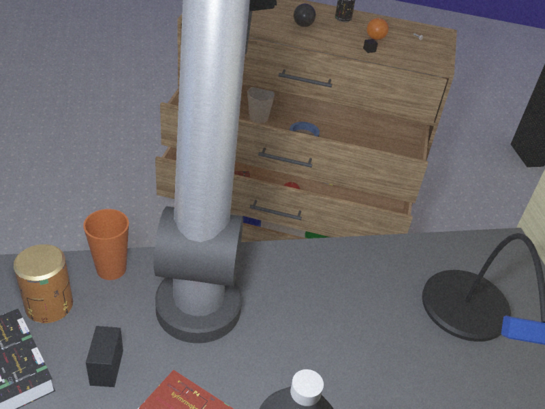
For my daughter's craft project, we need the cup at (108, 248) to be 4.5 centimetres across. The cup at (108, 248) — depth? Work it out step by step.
Real span ~ 6.1 cm
Endpoints: (88, 244), (127, 244)
Span in pixels = 127 - 88 = 39 px
Focal length ~ 630 px
Depth = focal length * real span / span in pixels = 630 * 6.1 / 39 = 98.5 cm
